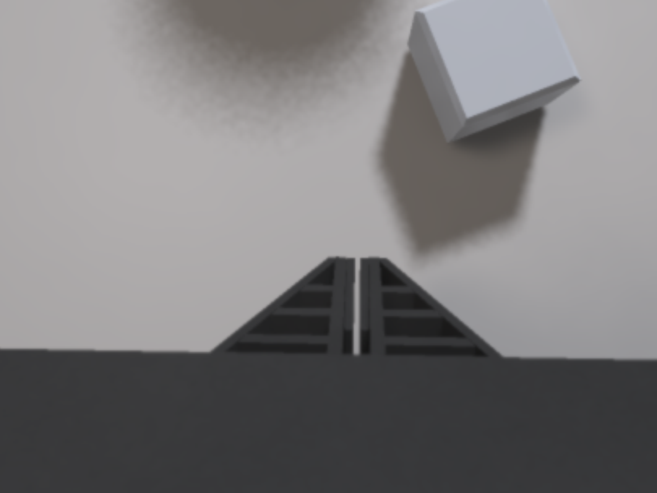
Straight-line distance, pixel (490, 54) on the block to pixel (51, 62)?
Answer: ~12.6 cm.
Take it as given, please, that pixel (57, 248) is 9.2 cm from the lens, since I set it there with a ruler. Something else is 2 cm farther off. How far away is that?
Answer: 11.2 cm.
